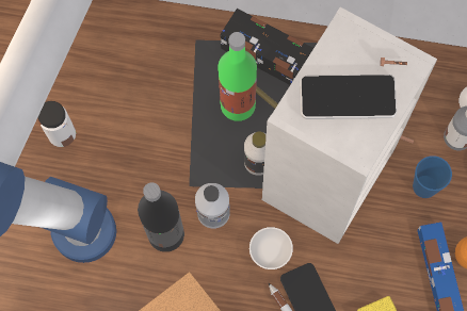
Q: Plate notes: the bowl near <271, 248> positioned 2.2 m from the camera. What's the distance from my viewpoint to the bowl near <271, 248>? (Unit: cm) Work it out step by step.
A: Distance from the camera = 220.0 cm (as stated)
Answer: 220.0 cm
